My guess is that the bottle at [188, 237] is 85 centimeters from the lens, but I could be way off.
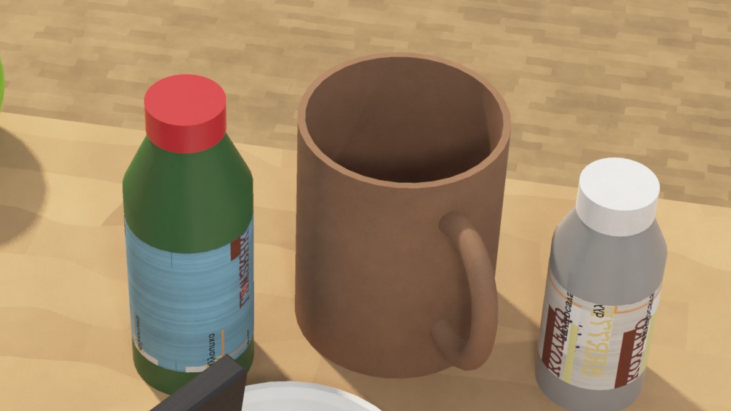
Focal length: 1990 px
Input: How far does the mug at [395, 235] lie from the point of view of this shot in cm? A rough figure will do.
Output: 76 centimeters
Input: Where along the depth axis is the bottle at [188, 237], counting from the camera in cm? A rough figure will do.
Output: 74 centimeters
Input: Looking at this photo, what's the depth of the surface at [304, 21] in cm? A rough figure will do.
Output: 236 centimeters
